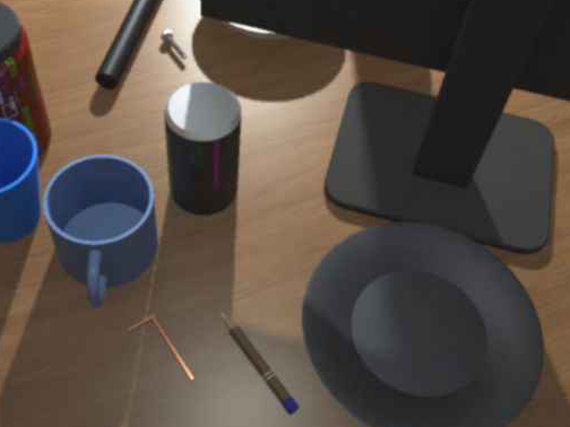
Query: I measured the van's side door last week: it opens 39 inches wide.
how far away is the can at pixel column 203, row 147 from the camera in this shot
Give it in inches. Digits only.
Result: 25.6
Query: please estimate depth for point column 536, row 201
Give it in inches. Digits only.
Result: 30.3
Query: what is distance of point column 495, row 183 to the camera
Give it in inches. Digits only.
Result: 30.6
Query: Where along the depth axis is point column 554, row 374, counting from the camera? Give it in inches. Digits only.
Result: 26.8
